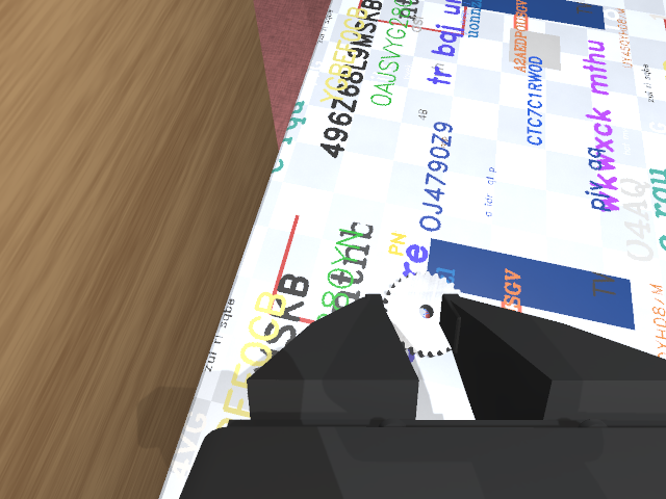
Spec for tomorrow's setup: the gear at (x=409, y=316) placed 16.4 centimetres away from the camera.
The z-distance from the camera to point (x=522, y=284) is 21.3 centimetres.
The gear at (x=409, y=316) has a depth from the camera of 19.6 centimetres.
